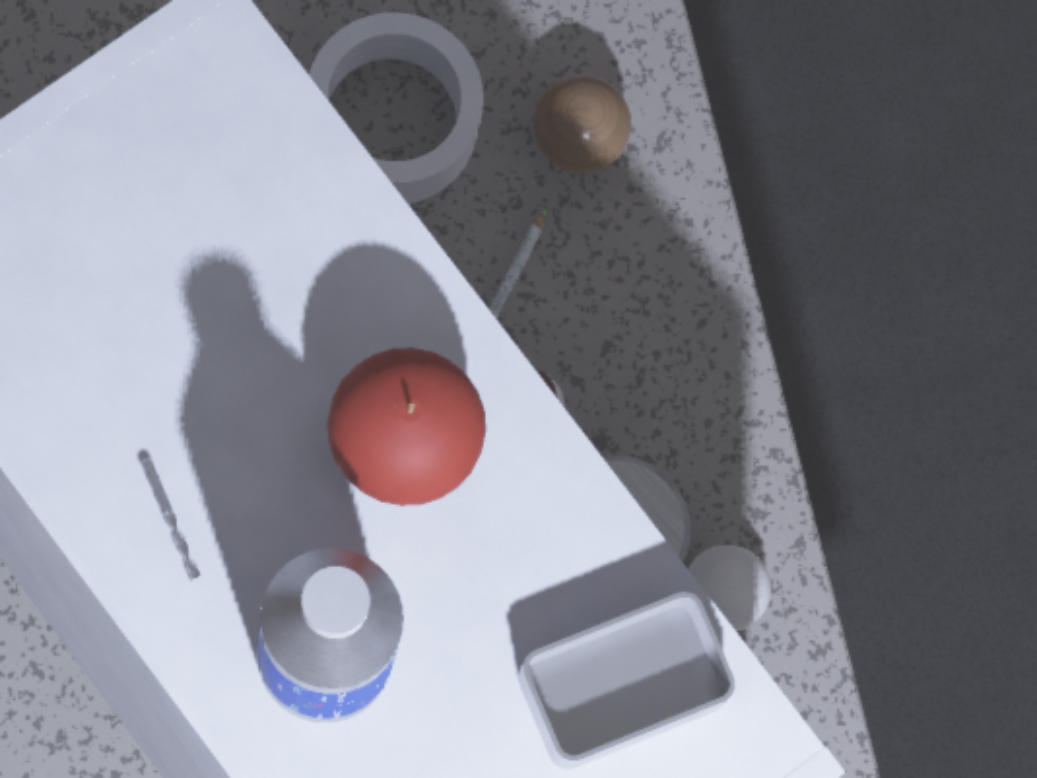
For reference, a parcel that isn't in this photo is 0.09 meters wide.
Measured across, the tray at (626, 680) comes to 0.06 meters.
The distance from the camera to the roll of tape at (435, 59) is 2.36 meters.
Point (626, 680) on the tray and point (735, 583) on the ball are 0.34 meters apart.
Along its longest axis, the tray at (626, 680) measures 0.1 meters.
